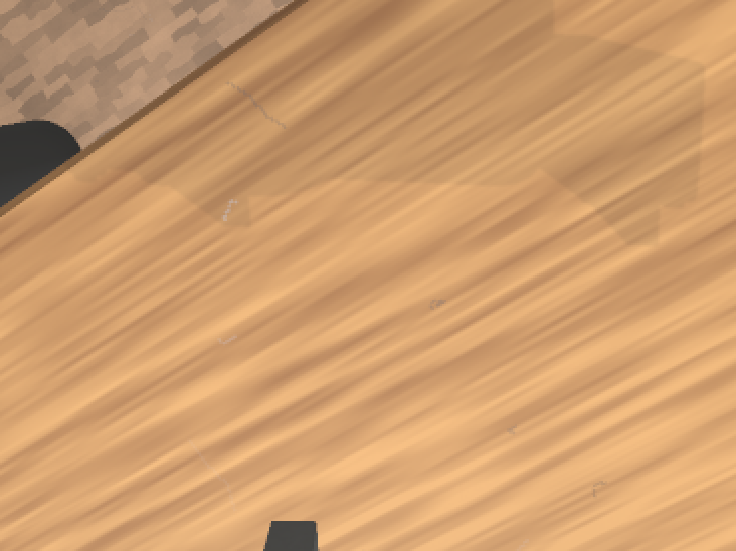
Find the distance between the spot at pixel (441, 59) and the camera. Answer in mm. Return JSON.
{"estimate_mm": 174}
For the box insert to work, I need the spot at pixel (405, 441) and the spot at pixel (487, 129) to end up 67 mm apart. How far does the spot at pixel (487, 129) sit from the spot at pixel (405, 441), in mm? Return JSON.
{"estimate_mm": 73}
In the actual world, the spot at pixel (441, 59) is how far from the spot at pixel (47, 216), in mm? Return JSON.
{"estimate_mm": 94}
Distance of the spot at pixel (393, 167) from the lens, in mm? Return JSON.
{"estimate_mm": 180}
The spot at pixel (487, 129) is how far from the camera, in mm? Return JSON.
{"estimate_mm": 176}
